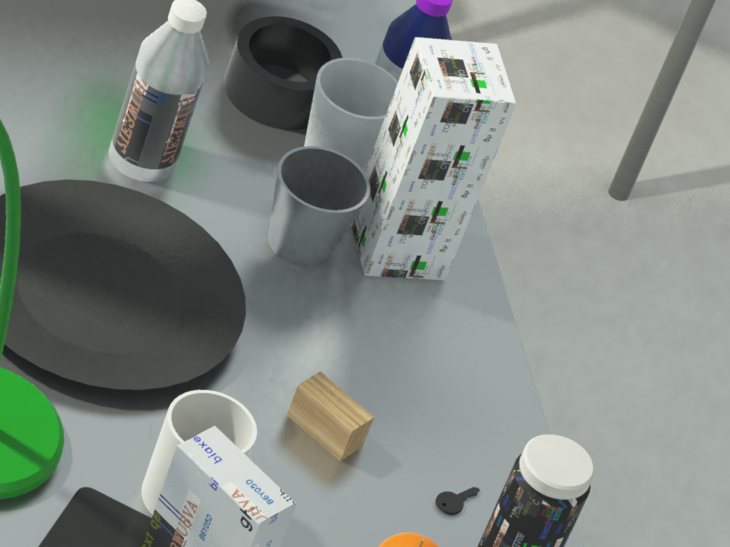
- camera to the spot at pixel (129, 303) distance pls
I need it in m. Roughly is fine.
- approx. 3 m
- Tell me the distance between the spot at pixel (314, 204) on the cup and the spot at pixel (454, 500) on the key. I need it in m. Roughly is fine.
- approx. 0.3 m
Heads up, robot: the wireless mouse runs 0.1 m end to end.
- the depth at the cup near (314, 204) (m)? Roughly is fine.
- approx. 3.1 m
